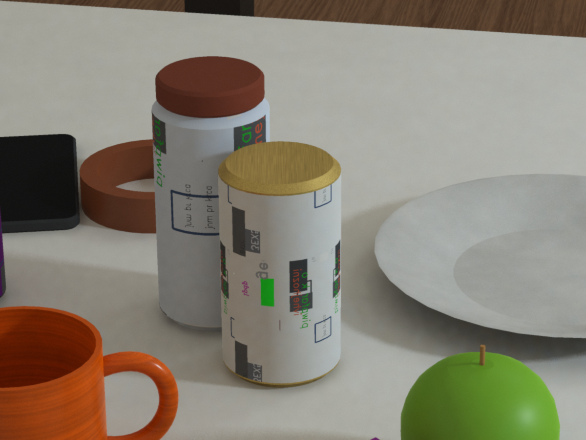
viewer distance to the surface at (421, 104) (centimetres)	148.5
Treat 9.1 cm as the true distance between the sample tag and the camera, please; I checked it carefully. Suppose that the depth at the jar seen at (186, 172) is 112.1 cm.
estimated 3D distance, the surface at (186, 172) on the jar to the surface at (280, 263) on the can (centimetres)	8.8
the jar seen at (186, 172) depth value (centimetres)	112.1
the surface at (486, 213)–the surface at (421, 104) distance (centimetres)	21.7
